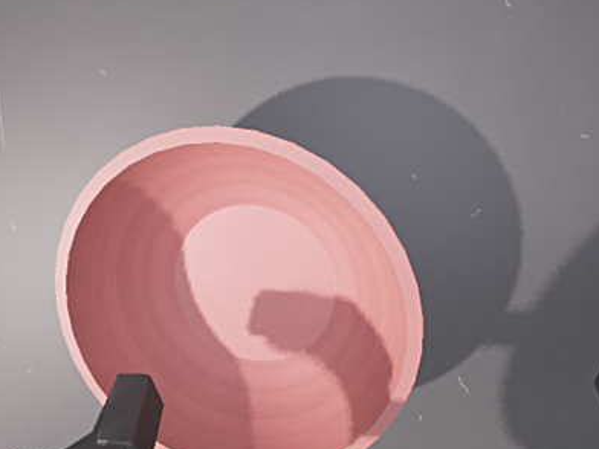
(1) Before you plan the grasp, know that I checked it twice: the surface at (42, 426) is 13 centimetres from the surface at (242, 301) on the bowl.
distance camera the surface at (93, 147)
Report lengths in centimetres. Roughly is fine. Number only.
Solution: 17
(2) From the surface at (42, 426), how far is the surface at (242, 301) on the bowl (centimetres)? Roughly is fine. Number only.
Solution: 13
